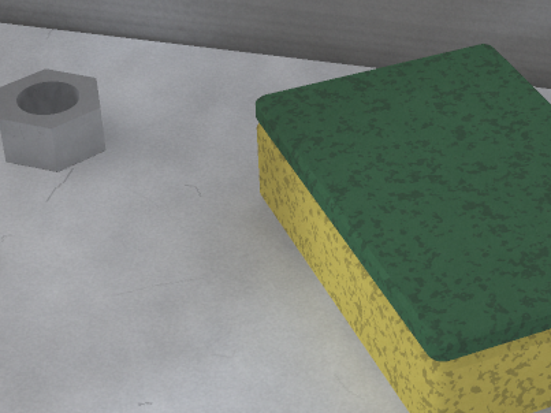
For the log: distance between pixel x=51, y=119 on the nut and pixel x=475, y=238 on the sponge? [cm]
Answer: That's roughly 12.6 centimeters.
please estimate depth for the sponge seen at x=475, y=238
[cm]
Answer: It's roughly 33.3 centimeters from the lens.
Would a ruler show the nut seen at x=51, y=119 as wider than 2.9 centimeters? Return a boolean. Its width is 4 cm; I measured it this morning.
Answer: true
